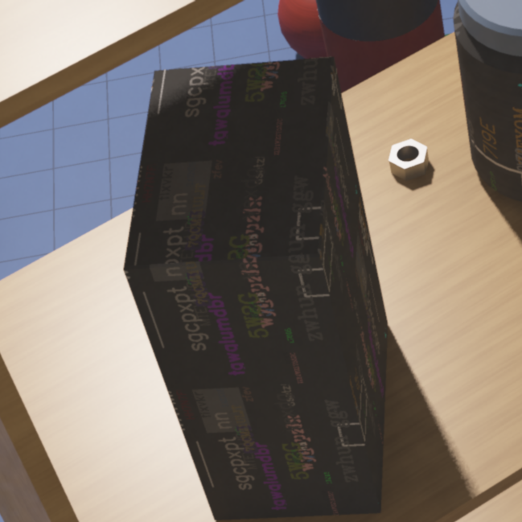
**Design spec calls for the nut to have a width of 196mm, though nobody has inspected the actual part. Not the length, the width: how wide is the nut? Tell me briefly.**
I'd say 18mm.

